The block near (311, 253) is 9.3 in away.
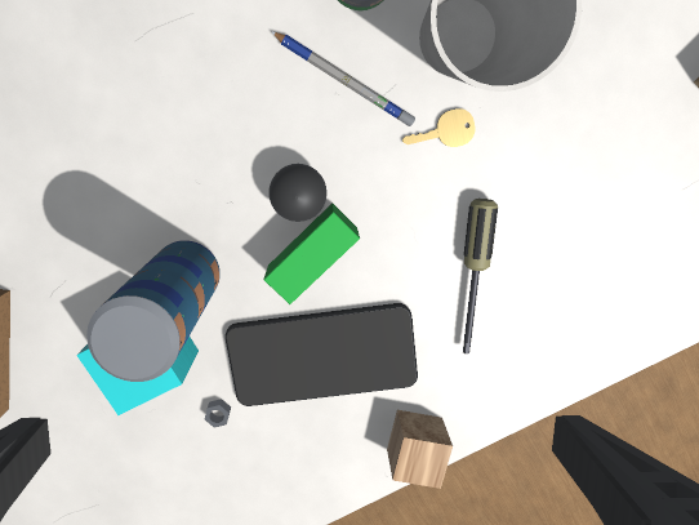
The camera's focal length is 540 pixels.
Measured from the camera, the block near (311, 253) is 9.3 in away.
